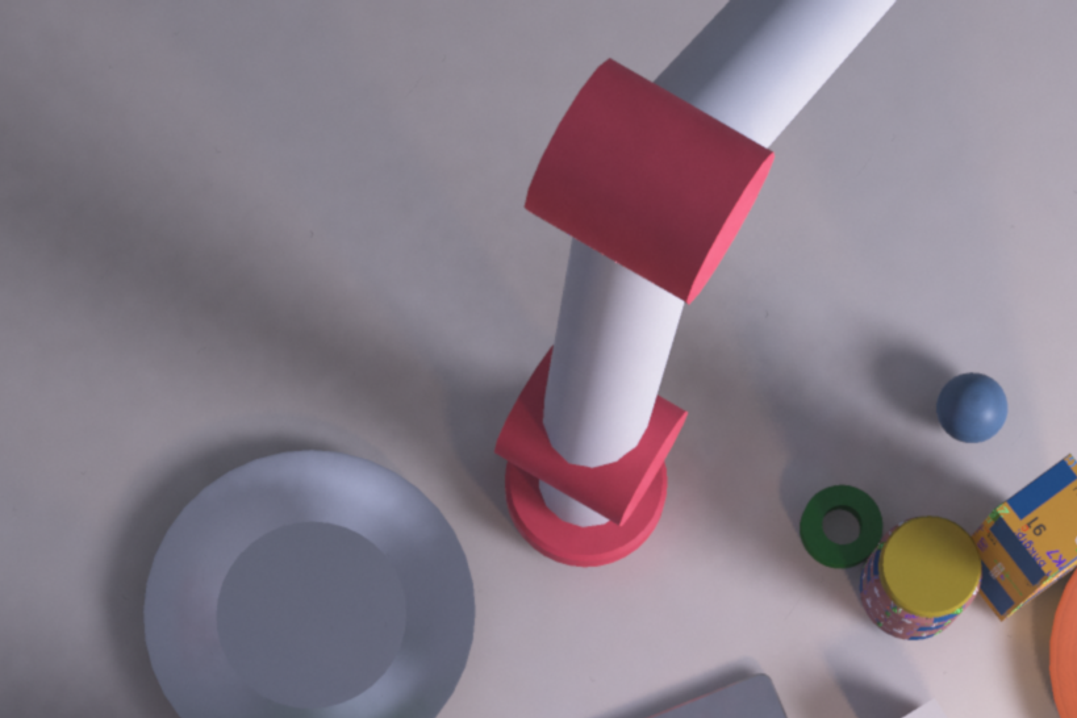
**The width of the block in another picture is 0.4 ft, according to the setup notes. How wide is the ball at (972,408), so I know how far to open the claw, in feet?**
0.2 ft

